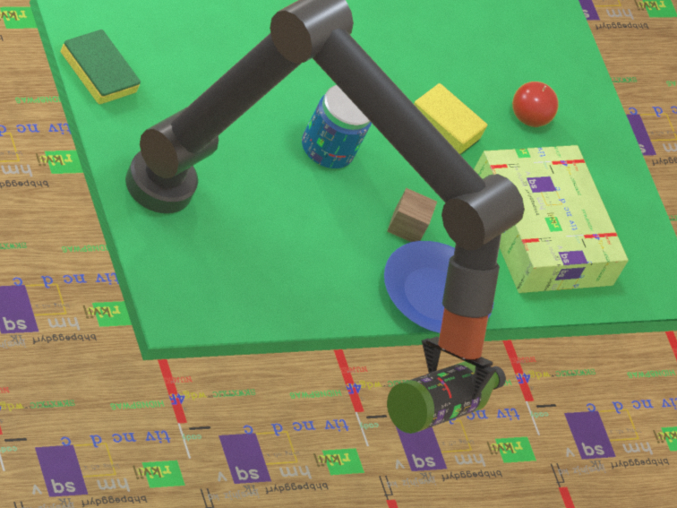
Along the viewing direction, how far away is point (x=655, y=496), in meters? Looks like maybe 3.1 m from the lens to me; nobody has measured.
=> 6.59 m
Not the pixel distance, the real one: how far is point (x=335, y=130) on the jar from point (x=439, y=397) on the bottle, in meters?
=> 0.55 m
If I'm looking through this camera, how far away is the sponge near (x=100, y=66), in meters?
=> 5.56 m
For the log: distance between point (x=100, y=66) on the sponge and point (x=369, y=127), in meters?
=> 0.39 m
